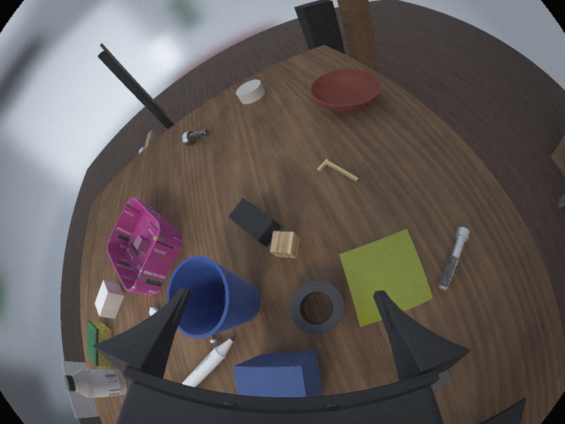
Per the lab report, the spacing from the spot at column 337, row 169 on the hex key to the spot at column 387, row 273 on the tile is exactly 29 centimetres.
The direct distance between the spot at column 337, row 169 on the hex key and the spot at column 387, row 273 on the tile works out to 29 centimetres.
